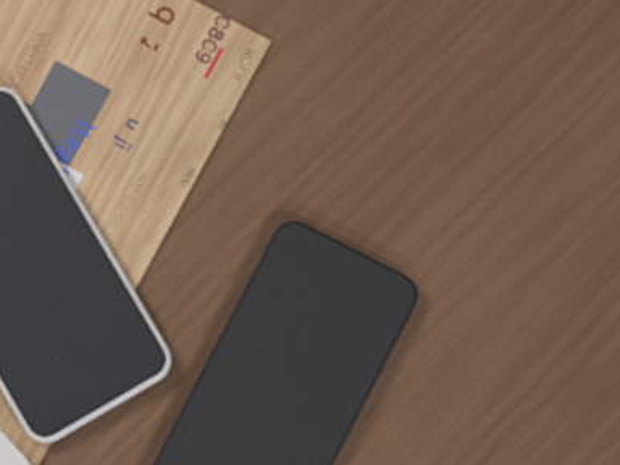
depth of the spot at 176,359 approx. 1.56 meters
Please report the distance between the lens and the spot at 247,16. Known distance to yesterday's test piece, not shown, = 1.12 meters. approx. 1.58 meters
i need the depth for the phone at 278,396 approx. 1.55 meters
